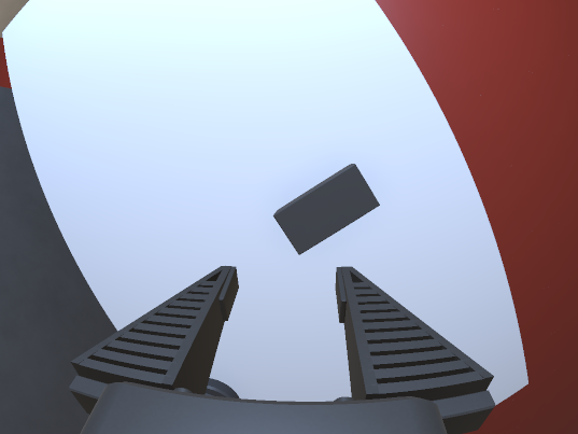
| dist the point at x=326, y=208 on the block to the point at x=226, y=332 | 21 centimeters. |
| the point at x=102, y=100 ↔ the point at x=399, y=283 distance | 45 centimeters. |
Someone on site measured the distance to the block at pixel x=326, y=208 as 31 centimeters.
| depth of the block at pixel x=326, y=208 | 31 centimeters. |
